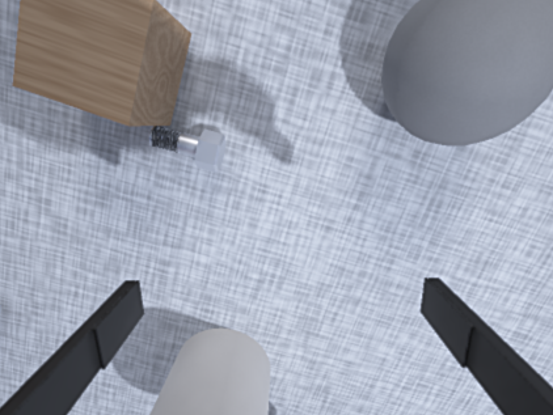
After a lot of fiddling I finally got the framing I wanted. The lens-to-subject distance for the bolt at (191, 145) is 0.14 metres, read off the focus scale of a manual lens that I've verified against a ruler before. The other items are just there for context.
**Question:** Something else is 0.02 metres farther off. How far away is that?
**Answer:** Going by the figure you gave, it's 0.16 metres.

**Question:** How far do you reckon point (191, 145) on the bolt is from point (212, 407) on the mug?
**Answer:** It comes to 0.112 metres.

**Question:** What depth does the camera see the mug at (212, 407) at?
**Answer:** That's 0.129 metres.

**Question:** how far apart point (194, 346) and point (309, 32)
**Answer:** 0.165 metres

